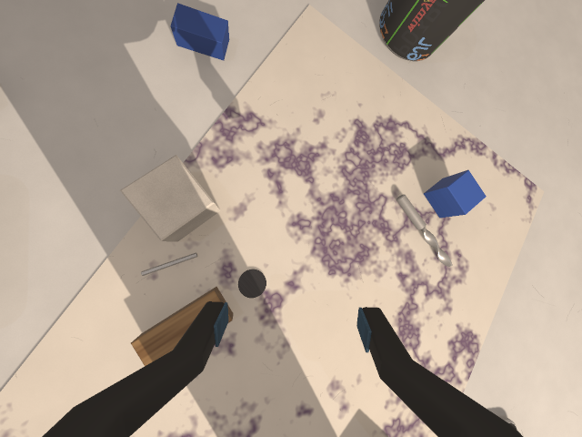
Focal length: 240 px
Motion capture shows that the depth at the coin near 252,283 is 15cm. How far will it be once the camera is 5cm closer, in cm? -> 10cm
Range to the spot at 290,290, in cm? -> Approx. 15.6cm
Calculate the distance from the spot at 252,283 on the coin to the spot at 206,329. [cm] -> Approx. 8cm
